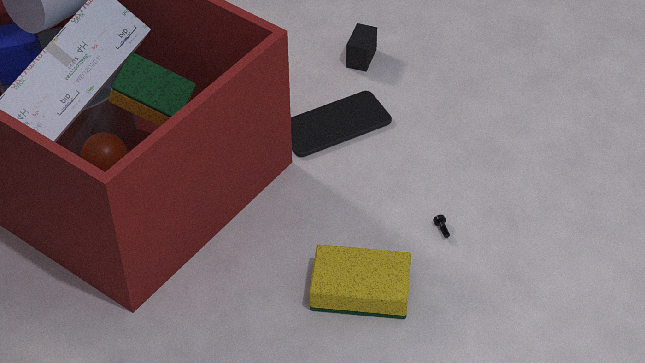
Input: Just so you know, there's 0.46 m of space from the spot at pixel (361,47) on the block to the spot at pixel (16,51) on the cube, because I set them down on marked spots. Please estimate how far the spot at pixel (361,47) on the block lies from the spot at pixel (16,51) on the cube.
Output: 0.46 m.
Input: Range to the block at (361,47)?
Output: ~1.56 m.
